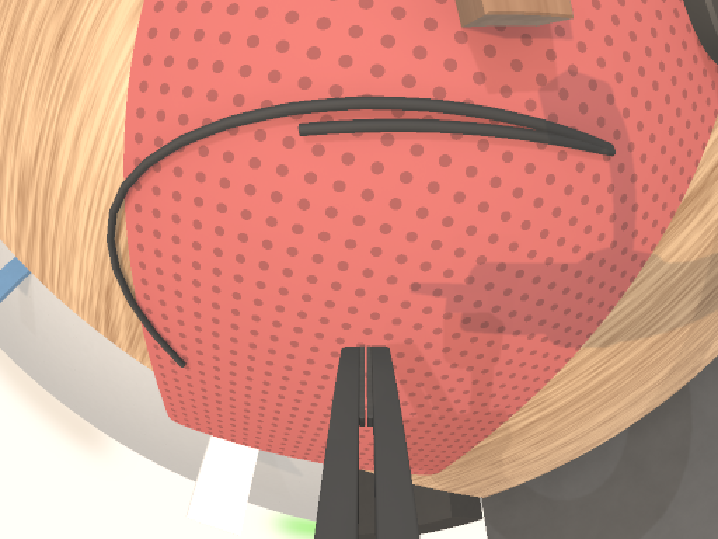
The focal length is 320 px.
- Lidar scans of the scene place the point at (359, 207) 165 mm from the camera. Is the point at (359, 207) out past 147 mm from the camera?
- yes
